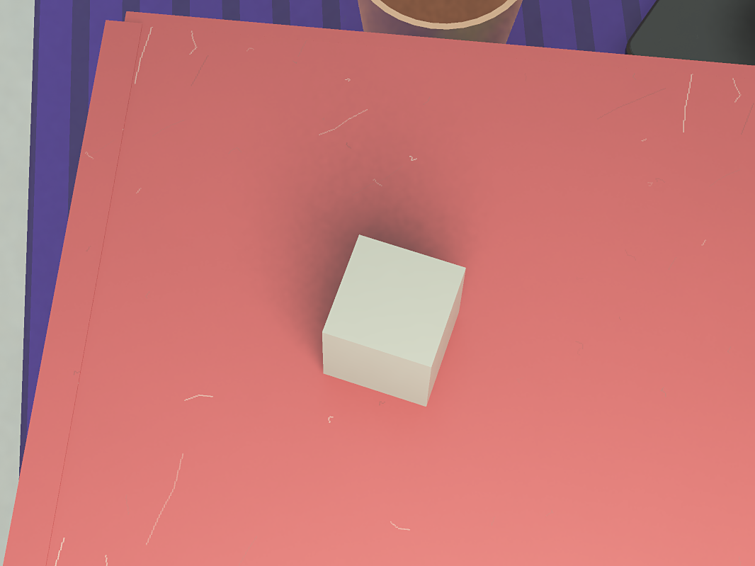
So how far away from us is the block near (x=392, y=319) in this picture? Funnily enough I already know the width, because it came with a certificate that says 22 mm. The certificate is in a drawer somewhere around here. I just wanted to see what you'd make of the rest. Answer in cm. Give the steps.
Actual span ≈ 2.2 cm, as given
Edges: (334, 301), (449, 338)
Span in the image = √((449 - 334)² + (338 - 301)²) = 121 px
Focal length ≈ 1690 px
Depth = focal length · actual span / span in the image = 1690 · 2.2 / 121 = 30.7 cm
